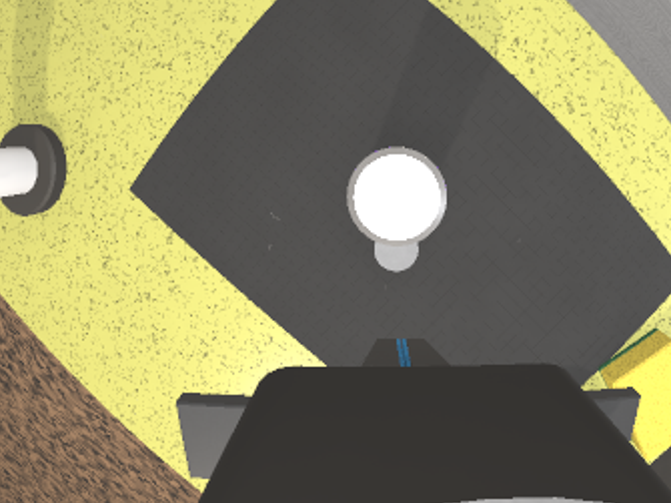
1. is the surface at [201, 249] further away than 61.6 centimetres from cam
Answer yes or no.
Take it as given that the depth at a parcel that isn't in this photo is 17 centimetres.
No
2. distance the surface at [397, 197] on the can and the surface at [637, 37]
approx 70.8 centimetres
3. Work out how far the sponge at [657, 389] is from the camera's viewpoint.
It's roughly 34.5 centimetres from the lens.
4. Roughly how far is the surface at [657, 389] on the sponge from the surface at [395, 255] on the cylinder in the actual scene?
approx 26.4 centimetres
